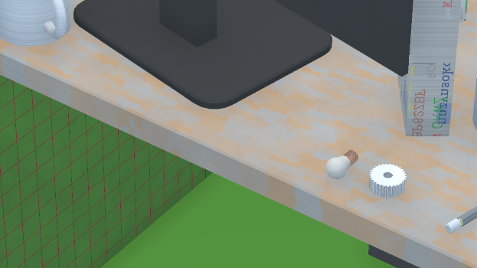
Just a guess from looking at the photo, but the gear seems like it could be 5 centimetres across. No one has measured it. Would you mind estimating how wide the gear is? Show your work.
Depth ≈ 169.7 cm
Endpoints: (369, 181), (405, 181)
Size in pixels = 405 − 369 = 36 px
Focal length ≈ 1950 px
Physical size = depth × size in pixels / focal length = 169.7 × 36 / 1950 = 3.1 cm
